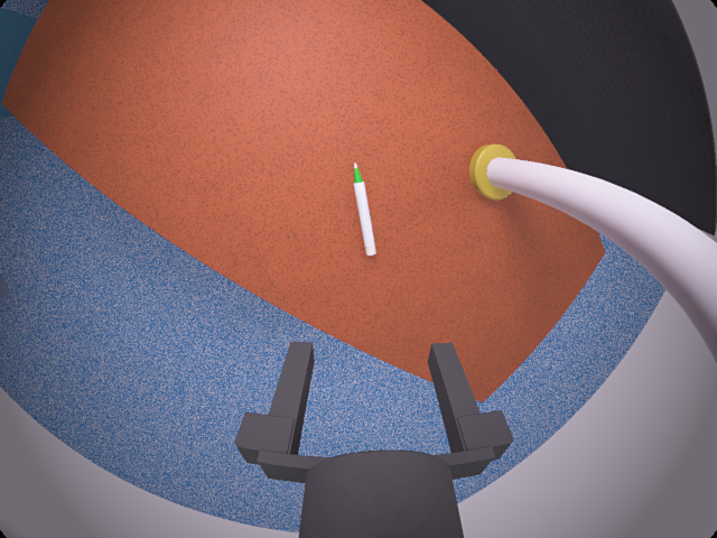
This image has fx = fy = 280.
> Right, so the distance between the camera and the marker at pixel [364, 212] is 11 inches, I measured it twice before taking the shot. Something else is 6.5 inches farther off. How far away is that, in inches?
17.5 inches
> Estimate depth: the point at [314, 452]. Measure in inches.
approximately 54.8 inches
